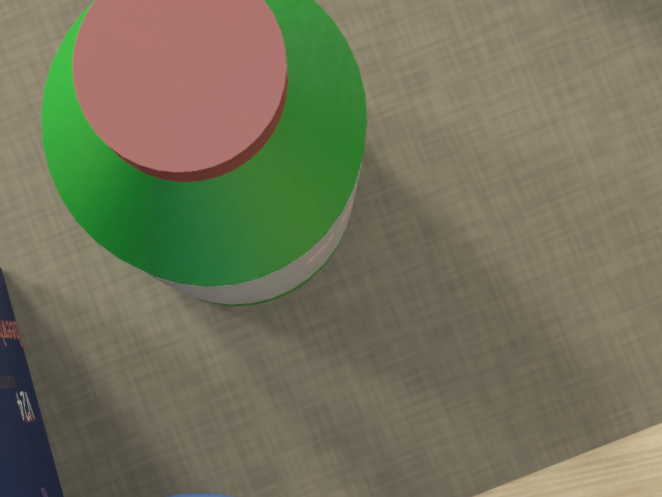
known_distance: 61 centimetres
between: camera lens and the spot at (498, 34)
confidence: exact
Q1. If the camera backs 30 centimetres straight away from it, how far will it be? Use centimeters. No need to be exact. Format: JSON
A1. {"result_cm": 91}

